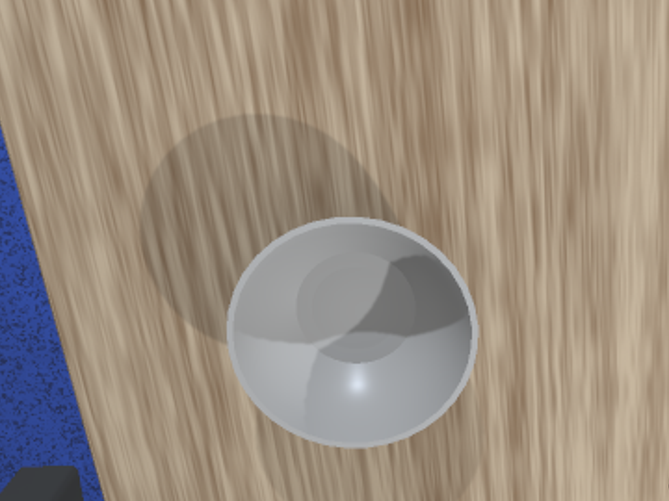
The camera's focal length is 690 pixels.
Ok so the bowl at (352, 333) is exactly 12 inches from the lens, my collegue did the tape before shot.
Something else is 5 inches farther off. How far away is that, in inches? 17 inches
